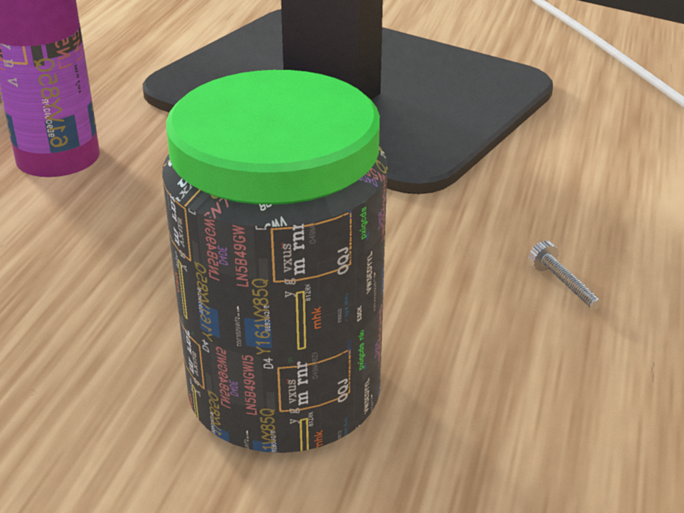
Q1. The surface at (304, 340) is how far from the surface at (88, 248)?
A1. Close to 7.5 inches.

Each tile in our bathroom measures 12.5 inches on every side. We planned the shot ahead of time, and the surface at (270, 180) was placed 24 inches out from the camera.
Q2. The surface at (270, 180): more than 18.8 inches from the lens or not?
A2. yep

